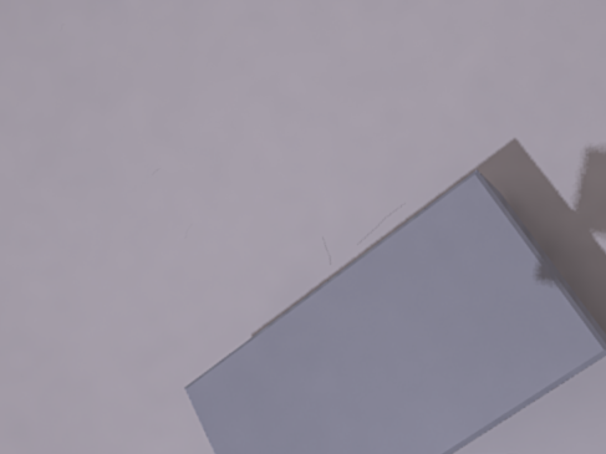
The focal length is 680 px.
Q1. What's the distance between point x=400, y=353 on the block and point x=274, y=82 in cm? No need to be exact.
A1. 13

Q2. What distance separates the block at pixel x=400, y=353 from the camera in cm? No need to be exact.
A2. 20

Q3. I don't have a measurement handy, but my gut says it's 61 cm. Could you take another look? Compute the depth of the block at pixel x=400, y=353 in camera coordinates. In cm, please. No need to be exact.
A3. 20

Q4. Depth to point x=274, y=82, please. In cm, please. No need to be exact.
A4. 27

